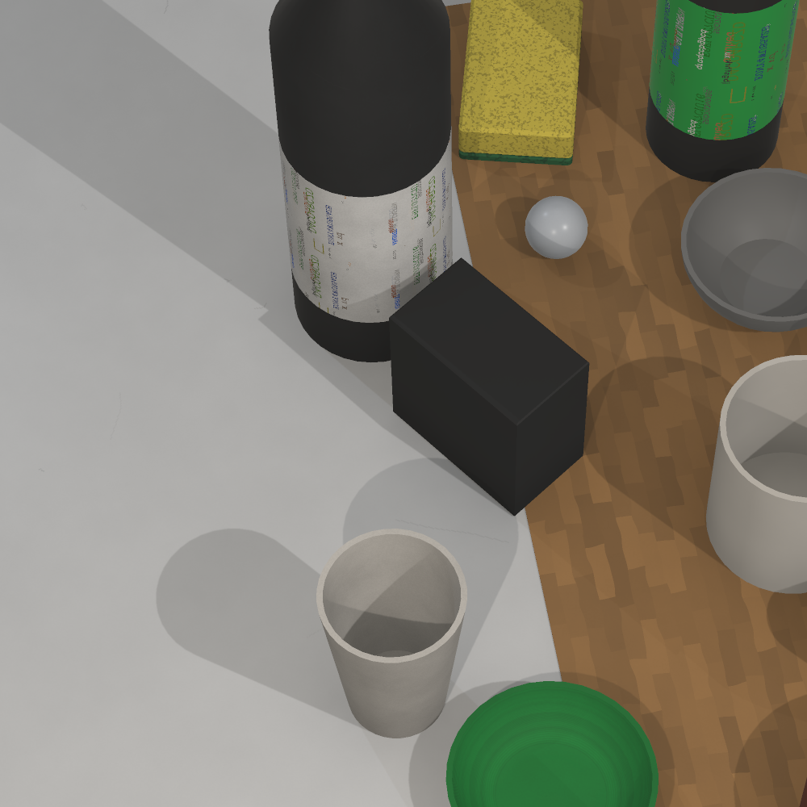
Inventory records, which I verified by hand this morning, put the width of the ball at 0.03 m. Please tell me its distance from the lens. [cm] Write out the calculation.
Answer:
Physical span = 3.0 cm (as stated)
Opposite edges: (525, 227), (587, 227)
Apparent span = 587 - 525 = 62 px
Focal length: about 2810 px
Distance from the camera = focal length * physical span / apparent span = 2810 * 3.0 / 62 = 136.0 cm
